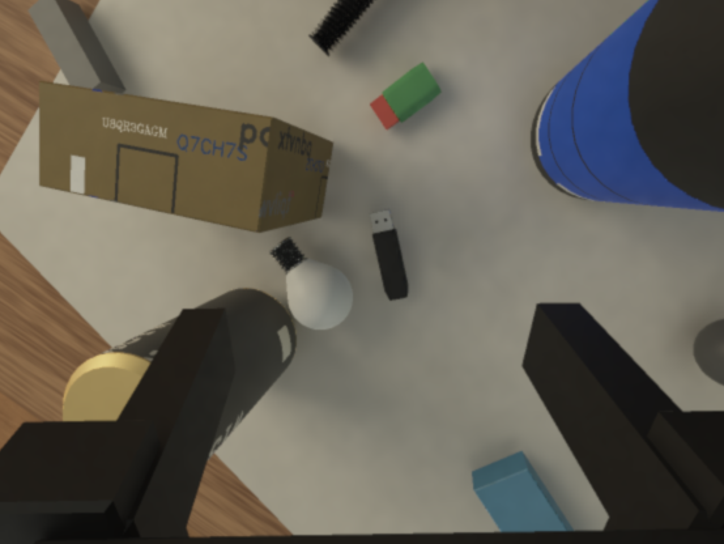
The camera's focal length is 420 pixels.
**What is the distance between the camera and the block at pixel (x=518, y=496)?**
250 mm.

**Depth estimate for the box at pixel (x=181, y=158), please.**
167 mm.

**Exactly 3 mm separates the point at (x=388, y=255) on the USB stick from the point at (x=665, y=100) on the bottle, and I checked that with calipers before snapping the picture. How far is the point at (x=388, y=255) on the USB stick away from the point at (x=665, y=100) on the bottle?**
3 mm can't be right. It looks like about 162 mm.

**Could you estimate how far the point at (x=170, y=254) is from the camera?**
282 mm.

